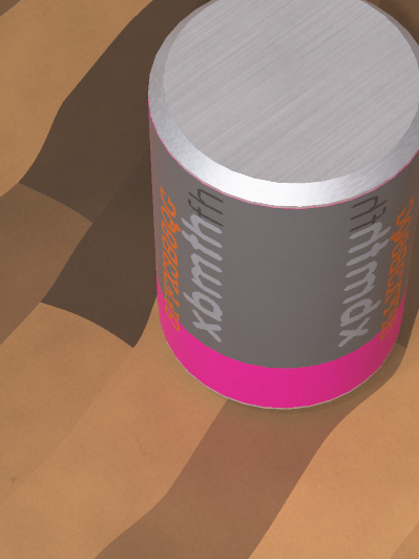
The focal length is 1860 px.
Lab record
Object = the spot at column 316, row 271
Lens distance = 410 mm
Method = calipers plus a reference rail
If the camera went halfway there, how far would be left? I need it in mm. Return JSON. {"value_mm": 205}
